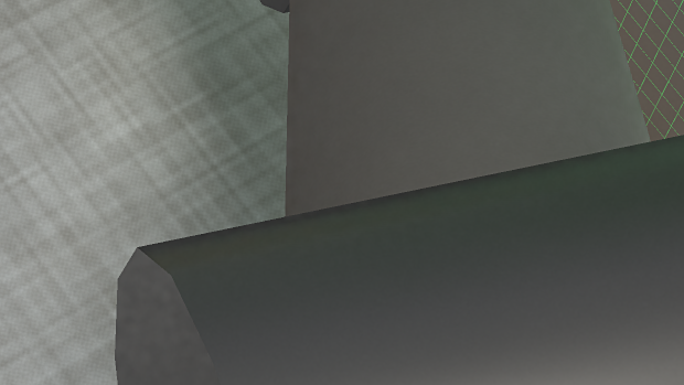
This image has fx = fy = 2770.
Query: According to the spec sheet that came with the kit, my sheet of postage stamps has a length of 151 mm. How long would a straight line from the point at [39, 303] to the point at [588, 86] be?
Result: about 377 mm
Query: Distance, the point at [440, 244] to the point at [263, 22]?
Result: about 504 mm
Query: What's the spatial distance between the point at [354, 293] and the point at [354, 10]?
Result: about 143 mm
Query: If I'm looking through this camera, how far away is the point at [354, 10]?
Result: about 487 mm
